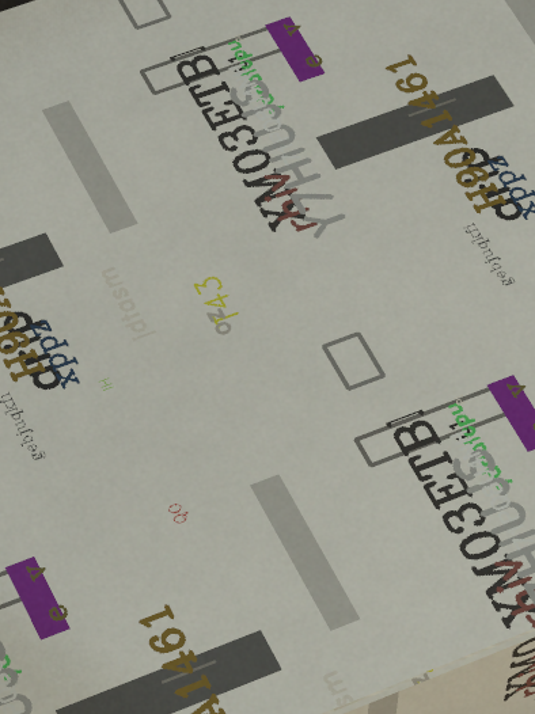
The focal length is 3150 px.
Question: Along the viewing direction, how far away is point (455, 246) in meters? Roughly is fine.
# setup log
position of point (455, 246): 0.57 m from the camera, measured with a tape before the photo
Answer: 0.57 m

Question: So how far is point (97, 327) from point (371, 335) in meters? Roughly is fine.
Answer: 0.05 m

